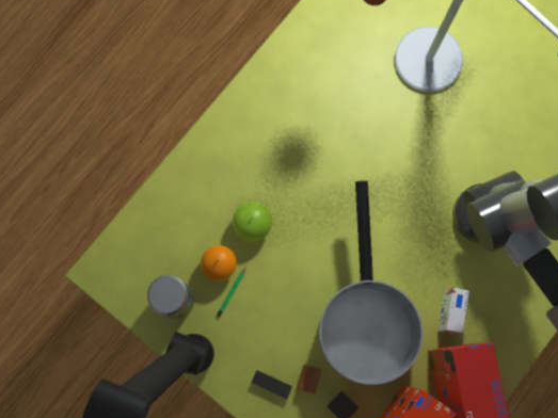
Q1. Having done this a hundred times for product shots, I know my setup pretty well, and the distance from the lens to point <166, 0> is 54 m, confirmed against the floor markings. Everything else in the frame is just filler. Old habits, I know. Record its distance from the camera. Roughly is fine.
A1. Roughly 2.4 m. The 54 m figure must have the wrong number or unit.

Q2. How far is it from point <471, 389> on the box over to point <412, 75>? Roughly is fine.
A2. ~0.6 m

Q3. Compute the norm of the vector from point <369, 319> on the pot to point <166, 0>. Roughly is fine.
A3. ~1.3 m

